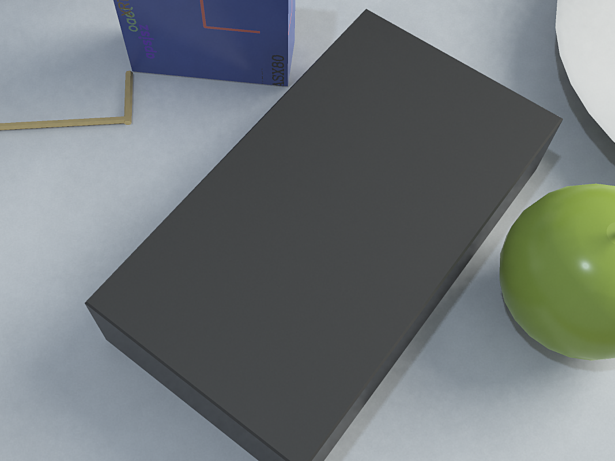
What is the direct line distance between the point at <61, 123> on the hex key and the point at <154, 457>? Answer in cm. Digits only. 16
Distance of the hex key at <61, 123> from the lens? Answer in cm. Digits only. 35
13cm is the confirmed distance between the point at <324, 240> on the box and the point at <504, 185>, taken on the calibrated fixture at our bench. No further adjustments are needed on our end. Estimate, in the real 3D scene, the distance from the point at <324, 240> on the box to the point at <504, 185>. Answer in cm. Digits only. 13
